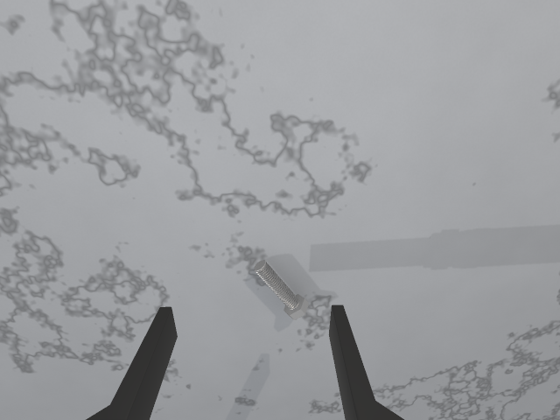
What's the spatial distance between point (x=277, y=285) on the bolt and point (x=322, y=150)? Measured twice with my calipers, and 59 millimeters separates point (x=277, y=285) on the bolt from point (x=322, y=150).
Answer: It's 59 millimeters.
